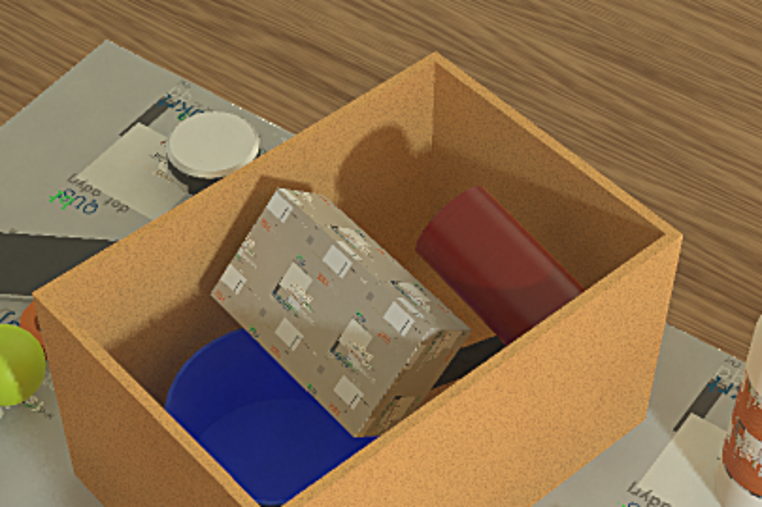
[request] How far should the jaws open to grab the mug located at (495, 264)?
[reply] 0.07 m
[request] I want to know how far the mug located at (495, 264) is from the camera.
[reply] 1.22 m
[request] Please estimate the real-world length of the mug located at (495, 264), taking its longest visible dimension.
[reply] 0.11 m
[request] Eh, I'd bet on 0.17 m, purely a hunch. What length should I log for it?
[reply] 0.11 m
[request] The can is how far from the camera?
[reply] 1.55 m
